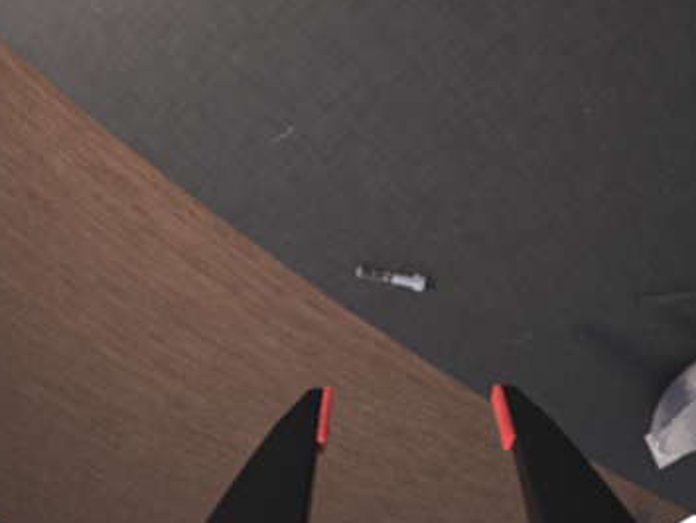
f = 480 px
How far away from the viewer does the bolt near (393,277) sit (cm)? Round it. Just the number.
26

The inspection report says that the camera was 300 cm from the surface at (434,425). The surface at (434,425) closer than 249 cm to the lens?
no

